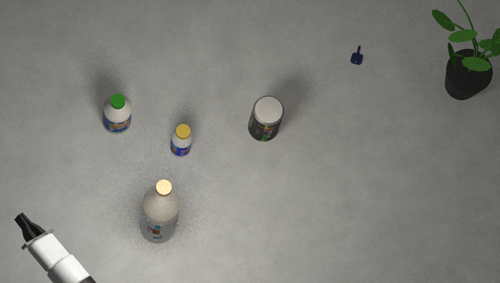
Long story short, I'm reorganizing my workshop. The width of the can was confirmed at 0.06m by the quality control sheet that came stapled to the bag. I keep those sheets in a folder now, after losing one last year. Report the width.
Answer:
0.06m
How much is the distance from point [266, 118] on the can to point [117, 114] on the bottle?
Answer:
0.3m
